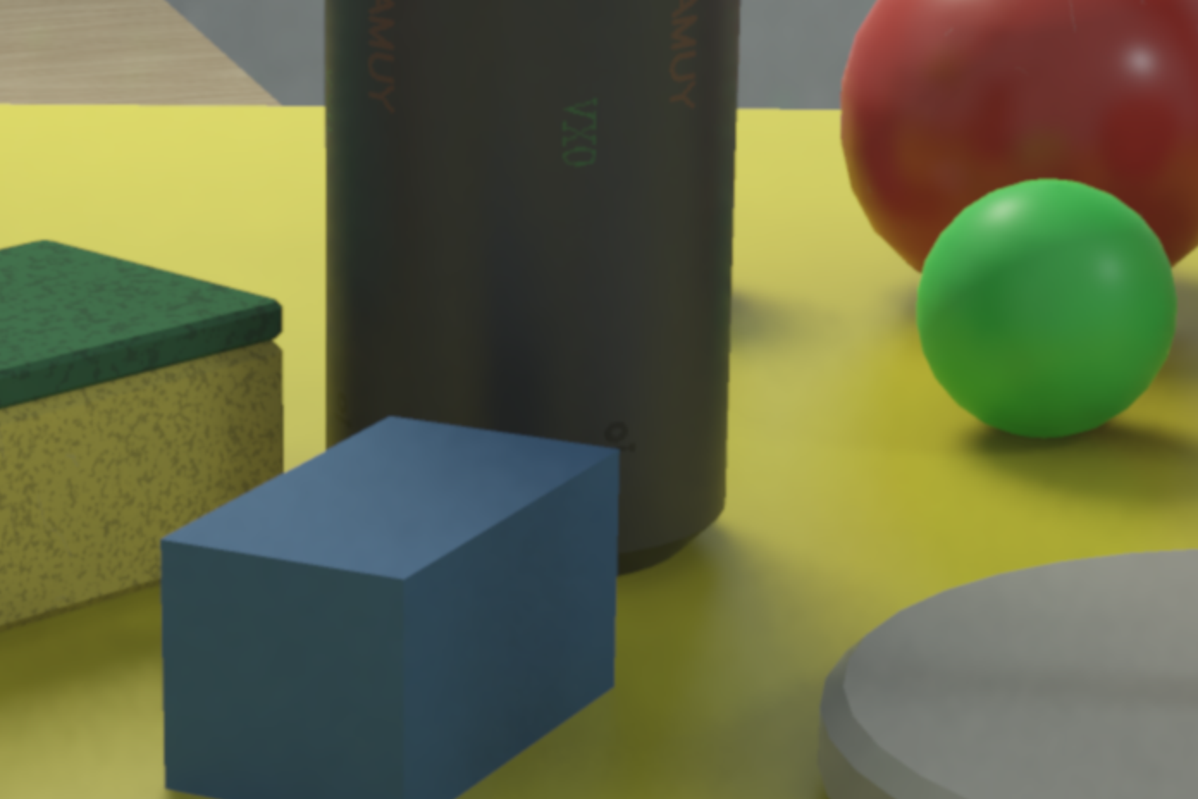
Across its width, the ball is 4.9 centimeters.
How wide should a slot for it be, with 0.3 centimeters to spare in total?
5.2 centimeters

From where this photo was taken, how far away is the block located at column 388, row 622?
65.7 centimeters

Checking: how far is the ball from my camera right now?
83.2 centimeters

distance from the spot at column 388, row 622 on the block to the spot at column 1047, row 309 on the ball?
23 centimeters

